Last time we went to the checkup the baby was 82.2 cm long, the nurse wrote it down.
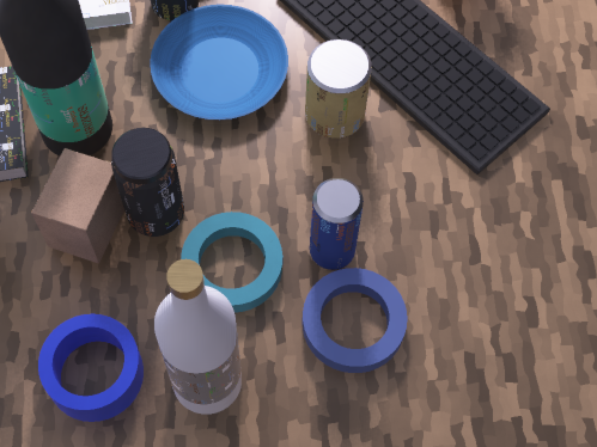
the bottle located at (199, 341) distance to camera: 92 cm.
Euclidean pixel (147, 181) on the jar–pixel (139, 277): 15 cm.
